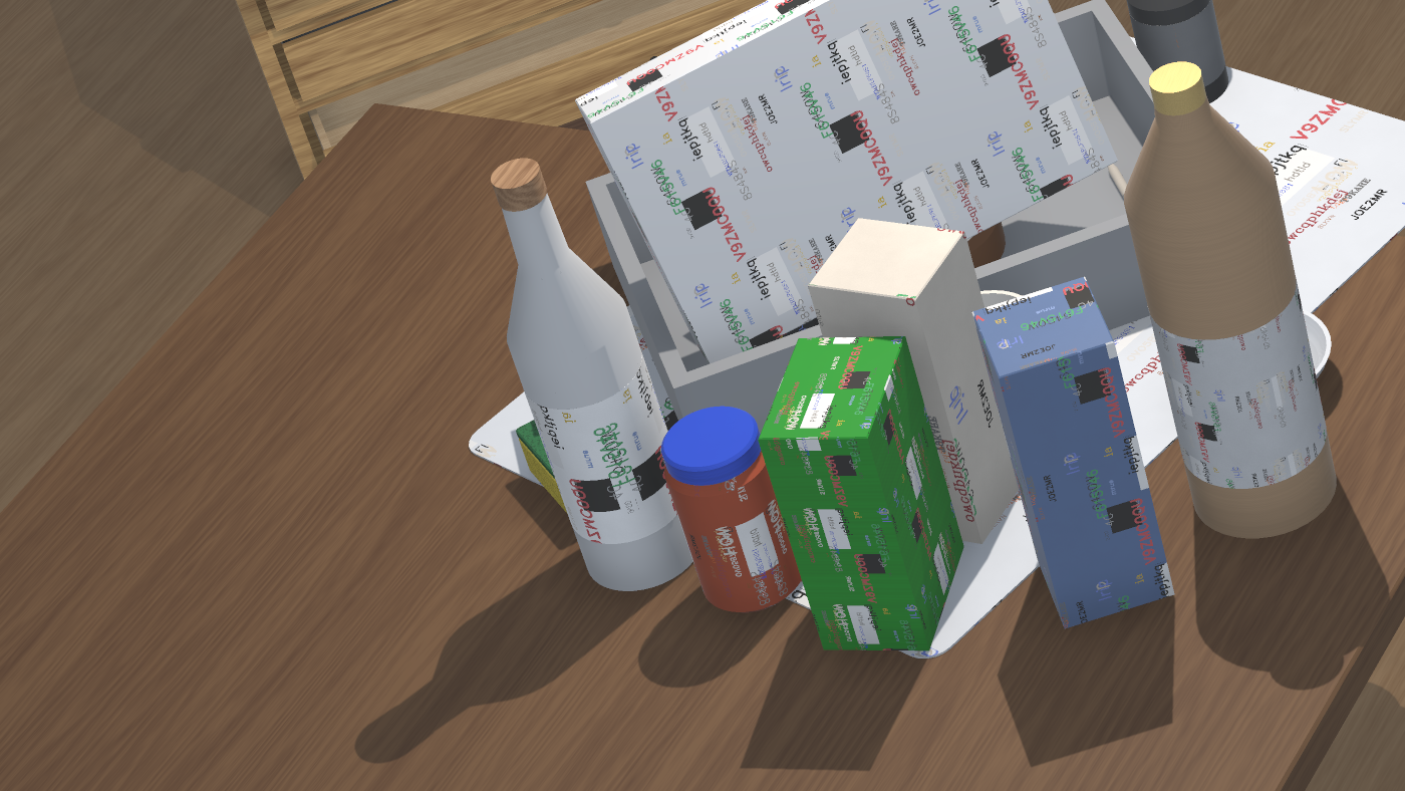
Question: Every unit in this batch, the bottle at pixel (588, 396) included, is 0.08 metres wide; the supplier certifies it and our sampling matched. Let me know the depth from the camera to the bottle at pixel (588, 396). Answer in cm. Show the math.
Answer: Physical size = 8.0 cm (from the question)
Edges: (525, 392), (642, 353)
Apparent size = sqrt((642 - 525)^2 + (392 - 353)^2) = 123 px
Focal length: about 4050 px
Depth = focal length * physical size / apparent size = 4050 * 8.0 / 123 = 263.4 cm
